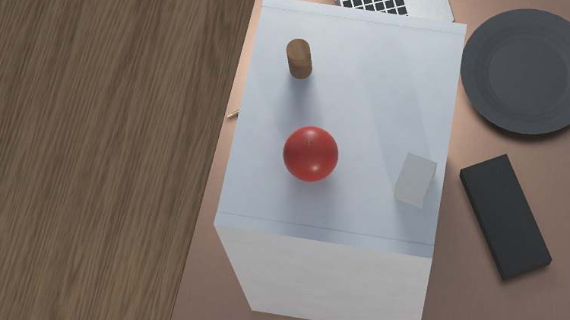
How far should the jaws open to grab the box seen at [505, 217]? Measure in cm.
roughly 9 cm
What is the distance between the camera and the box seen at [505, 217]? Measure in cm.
It's about 191 cm away.
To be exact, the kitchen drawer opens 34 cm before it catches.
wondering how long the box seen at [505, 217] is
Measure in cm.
It's about 21 cm long.
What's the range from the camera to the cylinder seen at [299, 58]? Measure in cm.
The cylinder seen at [299, 58] sits about 146 cm away.
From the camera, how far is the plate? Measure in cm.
It's roughly 204 cm from the lens.
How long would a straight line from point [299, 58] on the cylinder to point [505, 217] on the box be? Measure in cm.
Around 60 cm, point to point.
